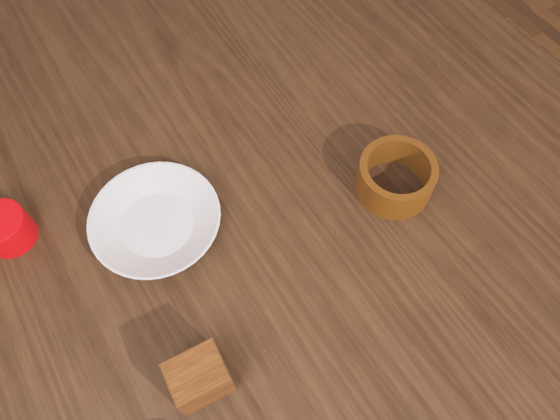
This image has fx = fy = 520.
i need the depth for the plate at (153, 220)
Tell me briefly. Maybe 642mm.
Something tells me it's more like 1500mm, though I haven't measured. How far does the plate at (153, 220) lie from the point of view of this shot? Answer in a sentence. I'd say 642mm.
